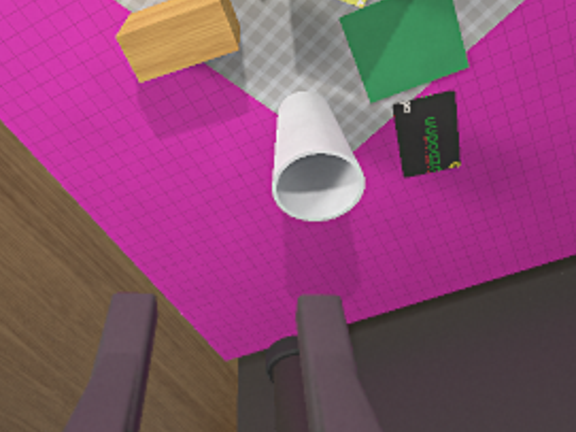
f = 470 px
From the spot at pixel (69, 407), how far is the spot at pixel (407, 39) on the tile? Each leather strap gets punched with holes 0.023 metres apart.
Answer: 2.306 metres.
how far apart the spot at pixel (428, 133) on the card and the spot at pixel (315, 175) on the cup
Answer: 0.122 metres.
